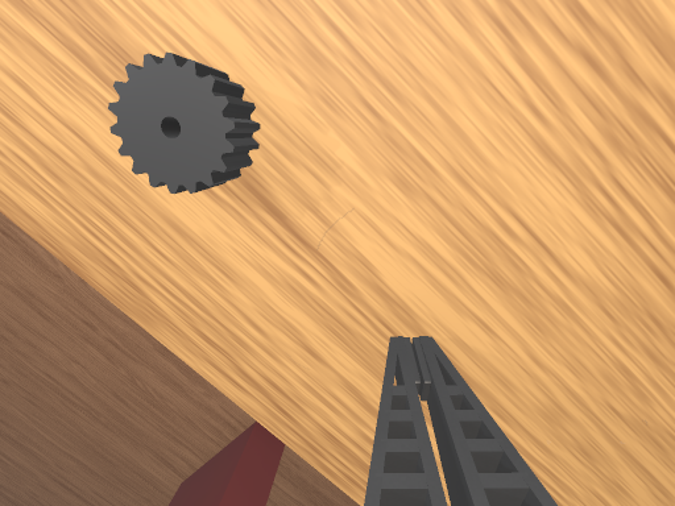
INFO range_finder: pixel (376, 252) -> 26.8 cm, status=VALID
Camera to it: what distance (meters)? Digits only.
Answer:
0.268
